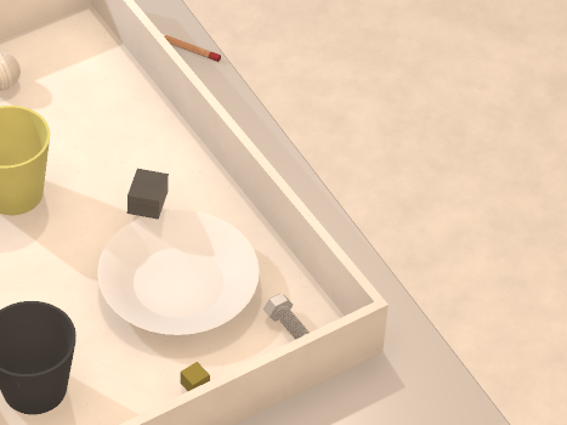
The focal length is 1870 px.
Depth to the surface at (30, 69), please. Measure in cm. 210 centimeters
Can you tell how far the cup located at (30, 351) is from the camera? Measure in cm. 182 centimeters
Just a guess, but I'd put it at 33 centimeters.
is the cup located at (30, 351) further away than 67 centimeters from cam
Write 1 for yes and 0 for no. 1
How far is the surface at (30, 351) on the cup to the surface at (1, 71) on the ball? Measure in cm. 38 centimeters
